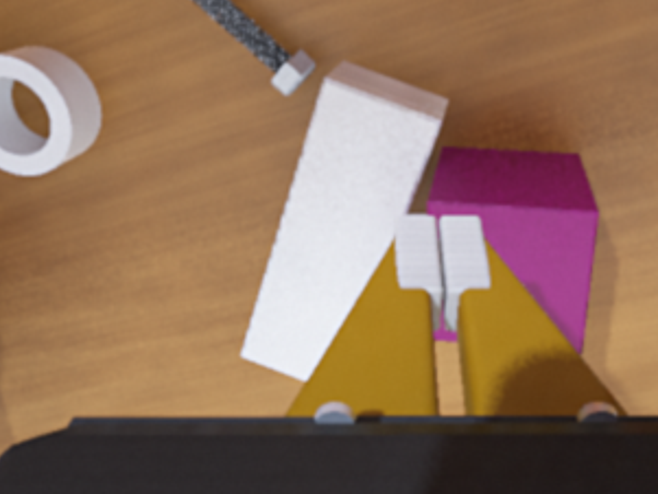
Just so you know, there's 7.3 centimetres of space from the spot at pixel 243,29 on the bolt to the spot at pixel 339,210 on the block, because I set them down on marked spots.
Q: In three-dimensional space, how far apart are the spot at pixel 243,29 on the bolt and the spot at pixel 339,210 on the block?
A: It comes to 7.3 centimetres.
